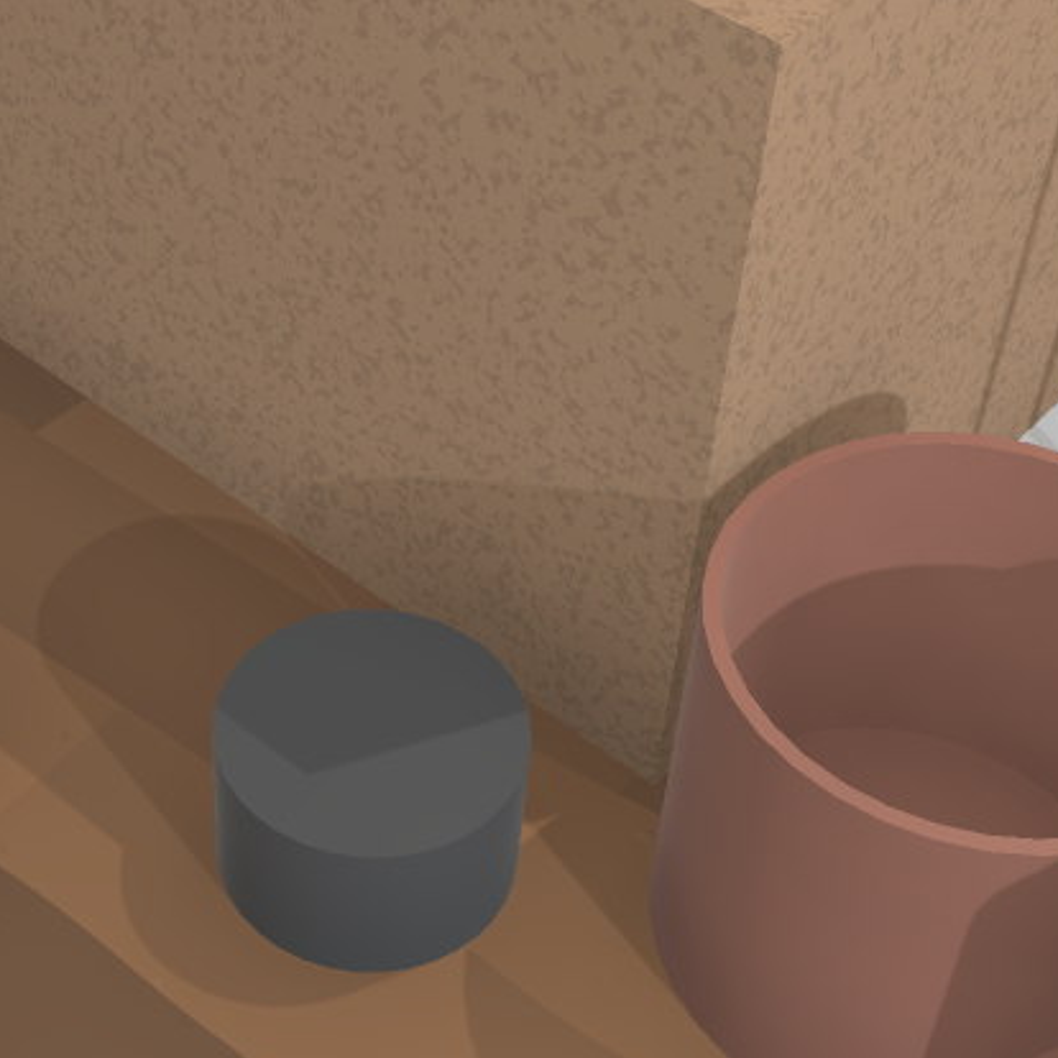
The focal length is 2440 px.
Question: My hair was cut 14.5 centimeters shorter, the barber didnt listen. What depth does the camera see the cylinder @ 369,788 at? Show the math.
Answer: Physical size ≈ 5.4 cm
Edges: (215, 790), (525, 790)
Apparent size = 525 - 215 = 310 px
Depth = focal length · physical size / apparent size = 2440 · 5.4 / 310 = 42.5 cm
